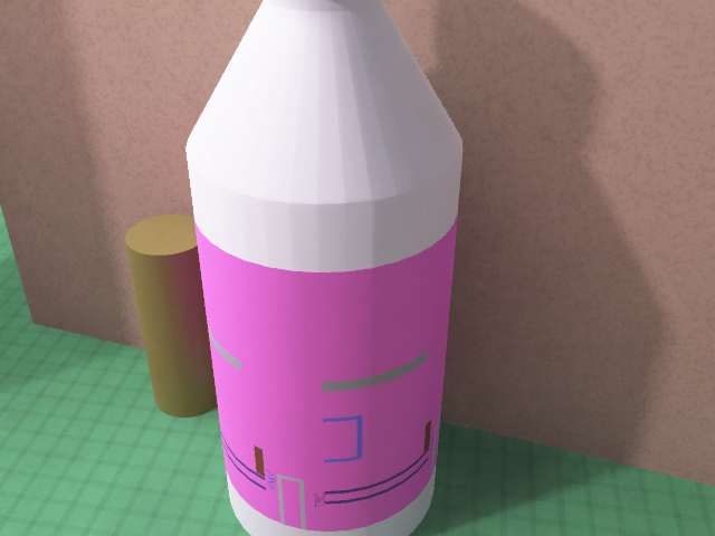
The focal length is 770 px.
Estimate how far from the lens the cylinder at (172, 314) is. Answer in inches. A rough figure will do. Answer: The camera is 10 inches from the cylinder at (172, 314).
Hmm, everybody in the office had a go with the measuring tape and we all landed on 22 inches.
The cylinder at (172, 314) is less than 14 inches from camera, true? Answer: No
